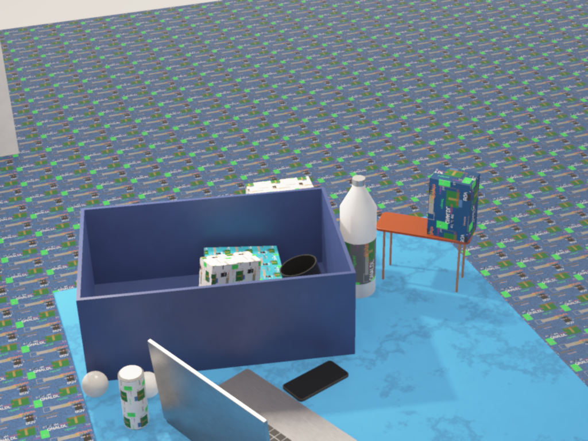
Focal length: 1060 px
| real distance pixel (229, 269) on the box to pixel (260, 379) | 0.26 m |
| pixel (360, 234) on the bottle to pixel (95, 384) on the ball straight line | 0.71 m |
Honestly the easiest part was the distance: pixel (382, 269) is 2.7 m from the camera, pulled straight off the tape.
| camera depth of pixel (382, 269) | 2.7 m |
